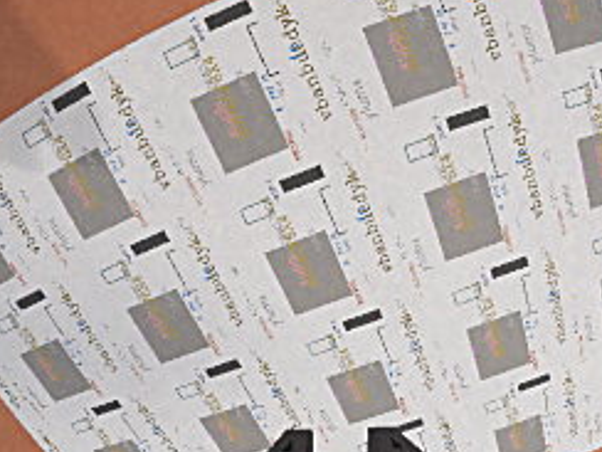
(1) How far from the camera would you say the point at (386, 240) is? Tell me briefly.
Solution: The depth of the point at (386, 240) is 166 mm.
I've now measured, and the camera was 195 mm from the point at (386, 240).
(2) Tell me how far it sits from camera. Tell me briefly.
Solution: The point at (386, 240) sits 195 mm from the camera.
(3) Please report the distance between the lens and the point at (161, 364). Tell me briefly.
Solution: The camera sees the point at (161, 364) at a depth of 216 mm.
